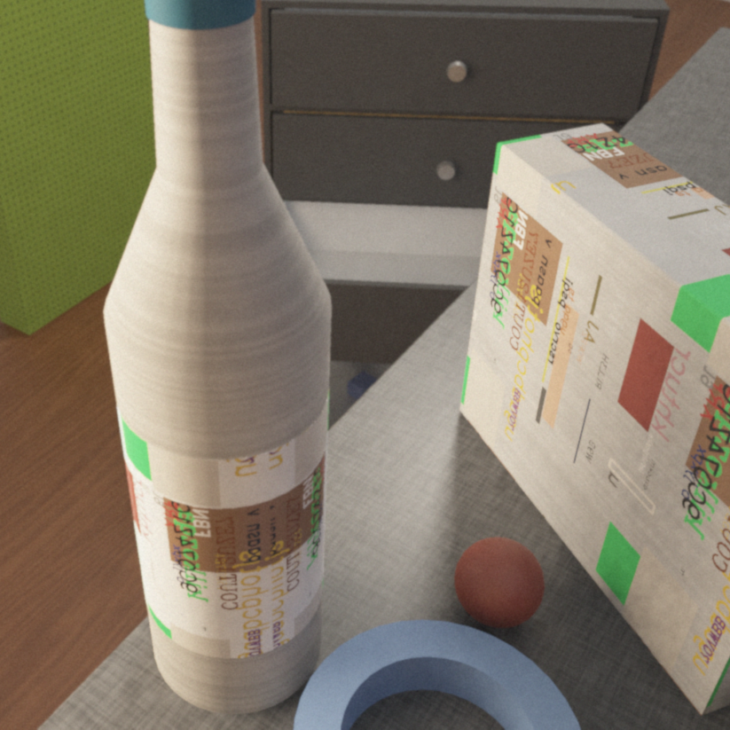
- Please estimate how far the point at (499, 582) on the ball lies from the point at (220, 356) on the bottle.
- about 0.196 m
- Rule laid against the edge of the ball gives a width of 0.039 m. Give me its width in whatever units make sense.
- 0.039 m
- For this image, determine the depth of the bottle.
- about 0.289 m
